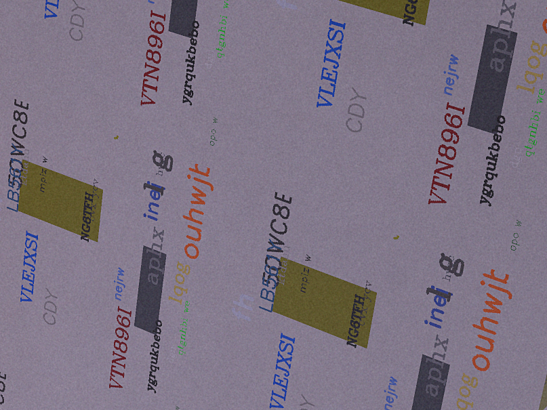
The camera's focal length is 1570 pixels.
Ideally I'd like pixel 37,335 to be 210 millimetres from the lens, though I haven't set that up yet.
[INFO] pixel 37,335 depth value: 454 millimetres
